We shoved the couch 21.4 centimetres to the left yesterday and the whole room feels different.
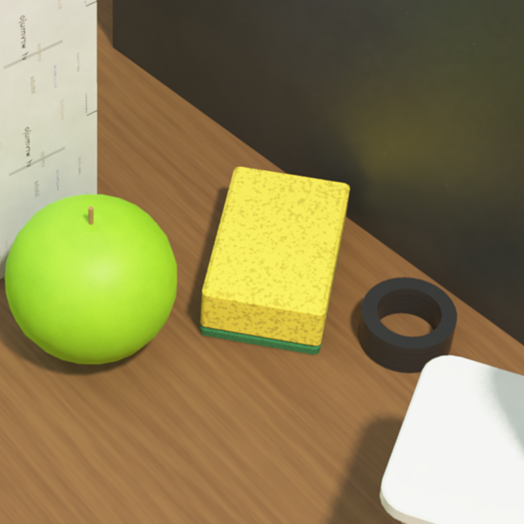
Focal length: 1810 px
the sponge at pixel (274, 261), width 6.2 centimetres.
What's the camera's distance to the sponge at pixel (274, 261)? 90.1 centimetres.
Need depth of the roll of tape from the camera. 91.5 centimetres.
